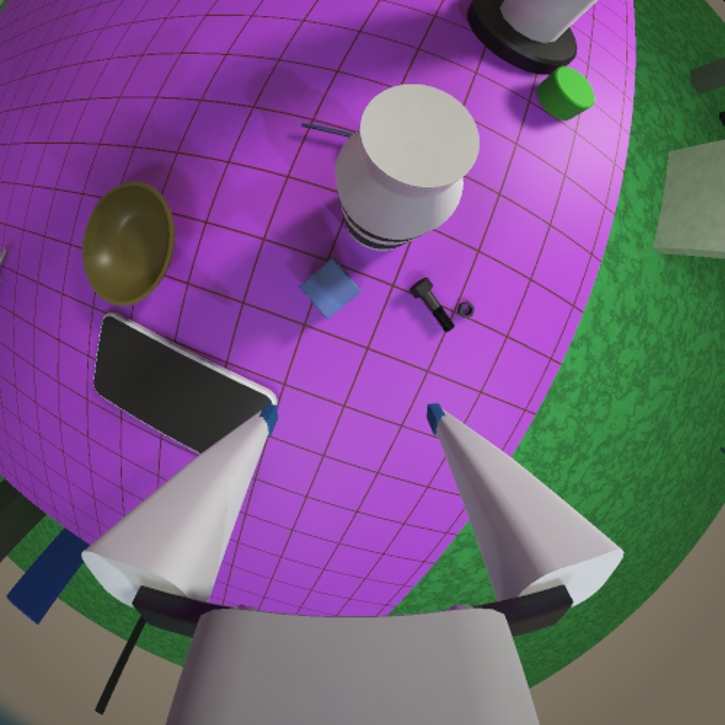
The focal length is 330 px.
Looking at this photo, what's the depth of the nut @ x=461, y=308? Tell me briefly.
Close to 201 mm.
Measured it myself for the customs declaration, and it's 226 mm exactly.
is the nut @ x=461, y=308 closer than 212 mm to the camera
Nope.
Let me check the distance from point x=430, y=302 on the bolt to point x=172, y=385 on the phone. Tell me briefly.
Straight line: 211 mm.
